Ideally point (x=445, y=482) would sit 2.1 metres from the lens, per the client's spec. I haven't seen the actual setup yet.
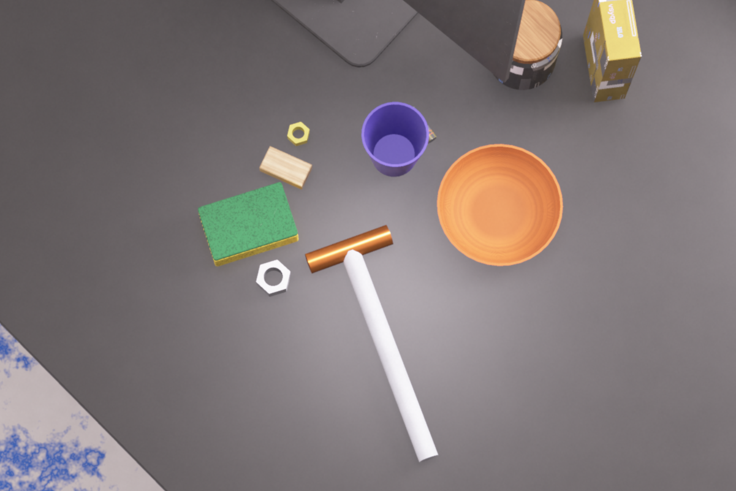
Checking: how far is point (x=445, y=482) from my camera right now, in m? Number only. 2.75
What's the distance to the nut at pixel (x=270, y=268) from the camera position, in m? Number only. 2.79
